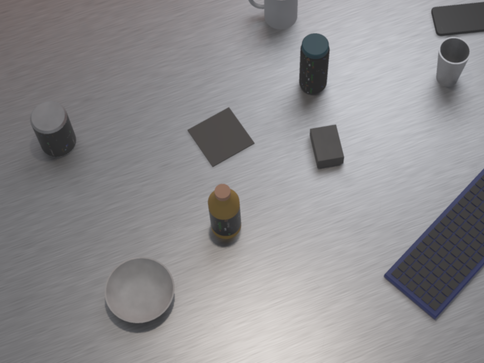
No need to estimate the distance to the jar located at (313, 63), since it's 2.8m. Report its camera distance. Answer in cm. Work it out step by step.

Distance from the camera = 280.0 cm (as stated)
There's nothing to calculate: the depth is 280.0 cm.
